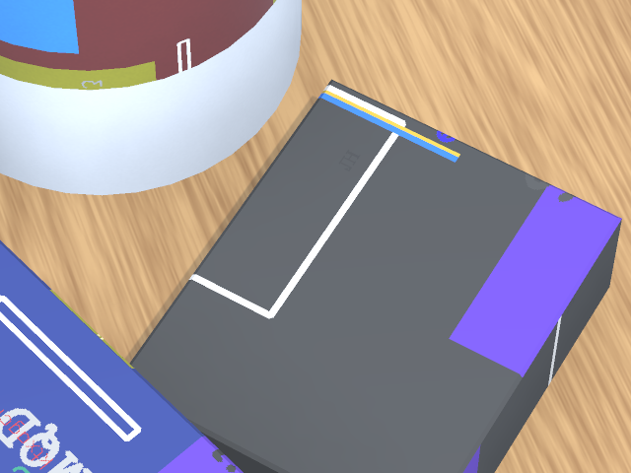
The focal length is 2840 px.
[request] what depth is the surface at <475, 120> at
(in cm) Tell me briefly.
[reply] Depth: 62.6 cm.
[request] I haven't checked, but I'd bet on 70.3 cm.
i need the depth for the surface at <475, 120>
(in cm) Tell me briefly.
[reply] I'd estimate 62.6 cm.
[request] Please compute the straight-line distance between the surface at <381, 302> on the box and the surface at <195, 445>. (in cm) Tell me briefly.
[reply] Roughly 6.7 cm.
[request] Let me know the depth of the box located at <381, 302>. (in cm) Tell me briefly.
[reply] 56.8 cm or so.
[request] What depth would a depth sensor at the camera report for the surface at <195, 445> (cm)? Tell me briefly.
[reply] Roughly 51.7 cm.
